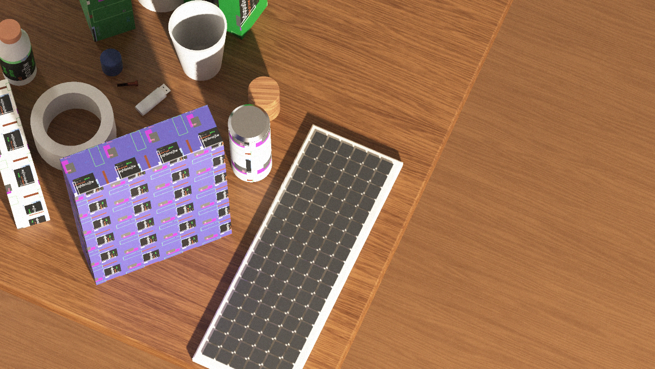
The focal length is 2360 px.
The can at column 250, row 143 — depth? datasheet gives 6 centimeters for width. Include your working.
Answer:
Actual size = 6.0 cm (your figure)
Edge pixels: (230, 144), (270, 142)
Size in the image = sqrt((270 - 230)**2 + (144 - 142)**2) = 40 px
Distance from the camera = focal length * actual size / size in the image = 2360 * 6.0 / 40 = 354.0 cm
